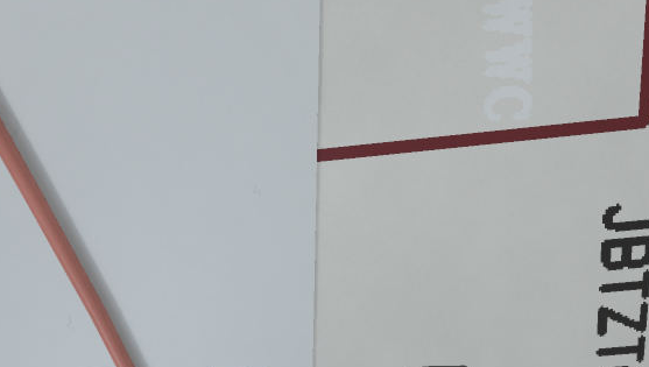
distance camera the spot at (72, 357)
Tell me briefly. 216 mm, roughly.
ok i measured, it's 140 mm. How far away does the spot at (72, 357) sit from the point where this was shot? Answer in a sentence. The depth is 140 mm.
